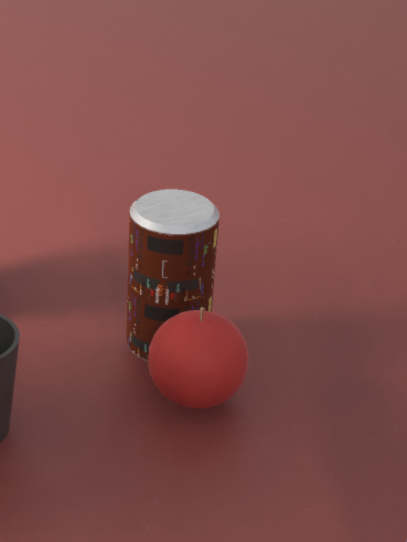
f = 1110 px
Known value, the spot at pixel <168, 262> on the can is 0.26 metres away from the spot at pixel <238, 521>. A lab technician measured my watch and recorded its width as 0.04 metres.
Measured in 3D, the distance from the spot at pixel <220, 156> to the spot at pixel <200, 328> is 0.57 metres.
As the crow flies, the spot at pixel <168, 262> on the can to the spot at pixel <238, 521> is 0.26 metres.
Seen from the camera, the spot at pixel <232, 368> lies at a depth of 1.02 metres.
